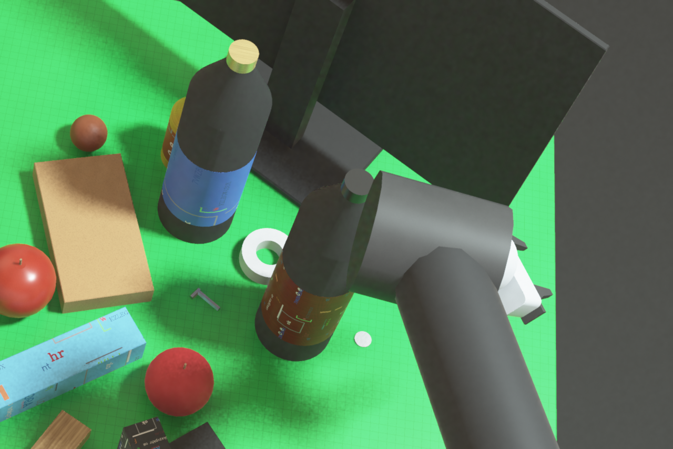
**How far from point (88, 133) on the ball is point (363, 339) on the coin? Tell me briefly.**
Straight line: 0.39 metres.

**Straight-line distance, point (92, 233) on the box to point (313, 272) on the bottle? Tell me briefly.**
About 0.29 metres.

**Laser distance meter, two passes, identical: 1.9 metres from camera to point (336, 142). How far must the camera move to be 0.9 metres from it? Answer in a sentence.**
That would be 1 metre.

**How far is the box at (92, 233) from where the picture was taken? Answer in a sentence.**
It's 1.74 metres away.

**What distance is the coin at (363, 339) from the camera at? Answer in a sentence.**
The depth is 1.78 metres.

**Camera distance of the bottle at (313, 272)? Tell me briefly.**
1.59 metres from the camera.

